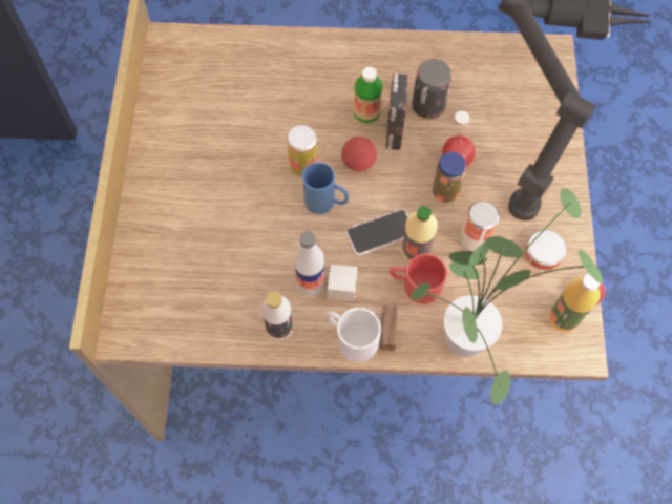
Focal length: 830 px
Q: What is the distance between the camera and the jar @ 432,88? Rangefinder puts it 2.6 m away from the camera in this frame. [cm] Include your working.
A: Depth = 260.0 cm, as given
No estimate is needed, so the answer is 260.0 cm.
